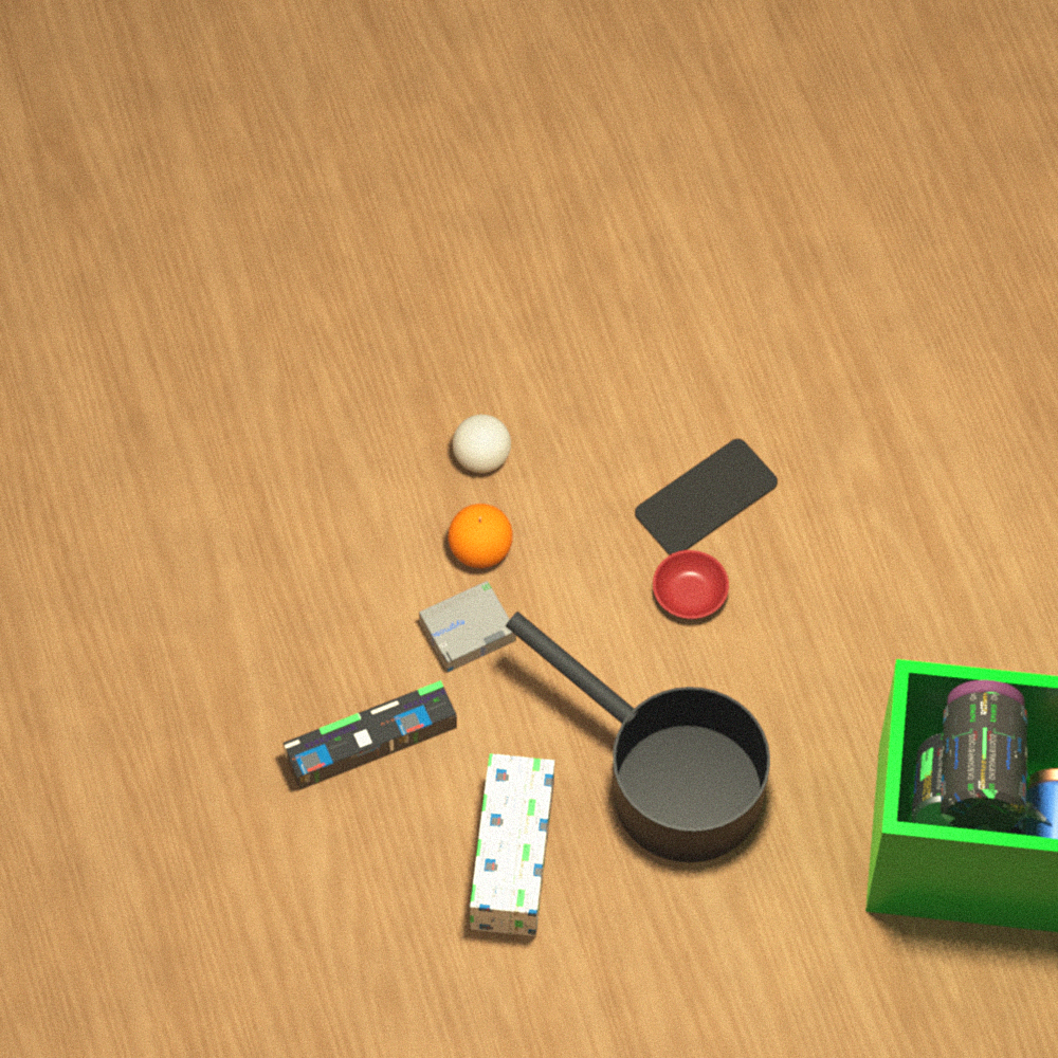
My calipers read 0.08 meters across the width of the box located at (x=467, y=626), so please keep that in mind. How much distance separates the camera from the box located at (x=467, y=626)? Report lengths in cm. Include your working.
Actual size = 8.0 cm (as stated)
Endpoints: (431, 643), (503, 609)
Size in the image = √((503 − 431)² + (643 − 609)²) = 80 px
Focal length ≈ 4000 px
Depth = focal length × actual size ÷ size in the image = 4000 × 8.0 ÷ 80 = 400.0 cm
